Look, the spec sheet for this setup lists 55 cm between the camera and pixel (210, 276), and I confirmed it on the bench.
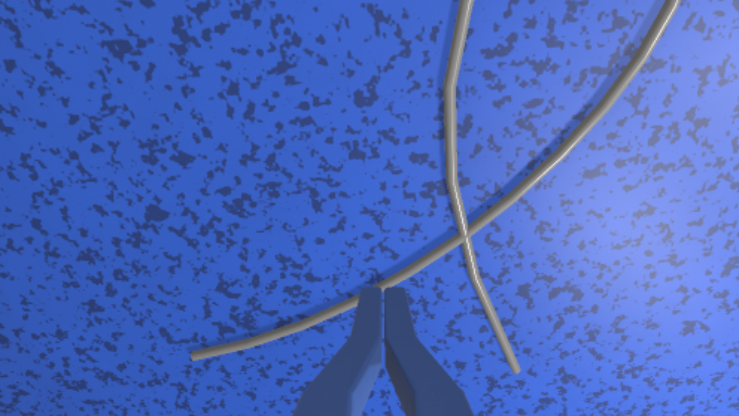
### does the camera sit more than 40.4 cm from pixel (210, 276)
Yep

